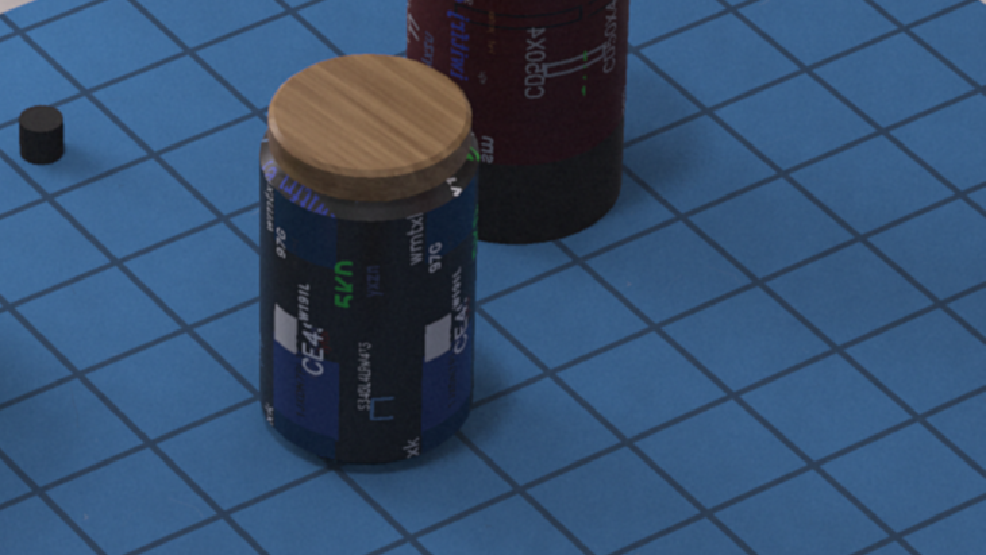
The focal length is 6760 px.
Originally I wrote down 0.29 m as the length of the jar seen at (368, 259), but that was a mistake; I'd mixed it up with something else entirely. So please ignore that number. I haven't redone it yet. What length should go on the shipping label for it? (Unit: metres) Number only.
0.16
